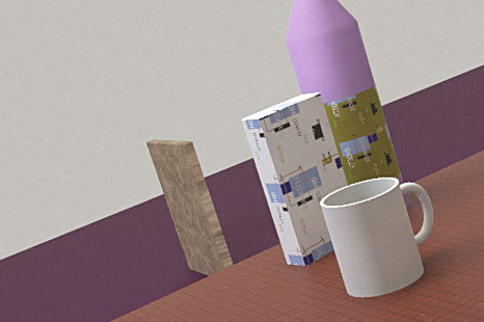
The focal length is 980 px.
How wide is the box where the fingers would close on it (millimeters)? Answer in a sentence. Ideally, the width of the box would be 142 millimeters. The box has a width of 94 millimeters.
